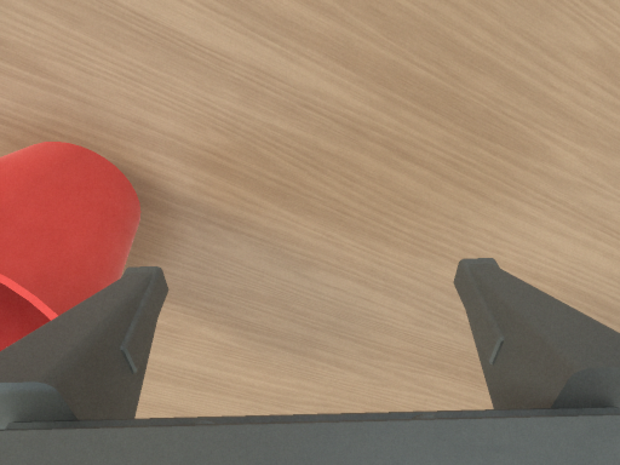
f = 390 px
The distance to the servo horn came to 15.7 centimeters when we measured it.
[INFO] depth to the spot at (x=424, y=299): 21.1 centimeters.
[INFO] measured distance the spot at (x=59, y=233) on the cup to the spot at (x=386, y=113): 12.1 centimeters.
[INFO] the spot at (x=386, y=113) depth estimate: 15.2 centimeters.
